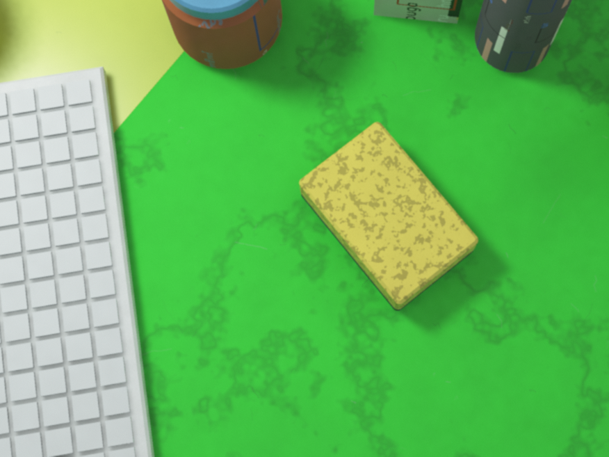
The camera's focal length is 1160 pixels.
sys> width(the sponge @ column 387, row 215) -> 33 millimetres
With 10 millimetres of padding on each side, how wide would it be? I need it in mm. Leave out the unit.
53
